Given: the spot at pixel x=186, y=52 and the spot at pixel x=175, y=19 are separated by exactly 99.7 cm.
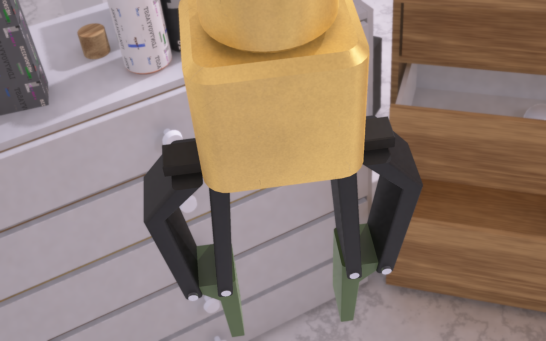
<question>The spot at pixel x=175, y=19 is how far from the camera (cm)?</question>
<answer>126 cm</answer>
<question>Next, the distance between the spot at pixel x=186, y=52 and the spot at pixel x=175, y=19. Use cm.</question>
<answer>99.7 cm</answer>
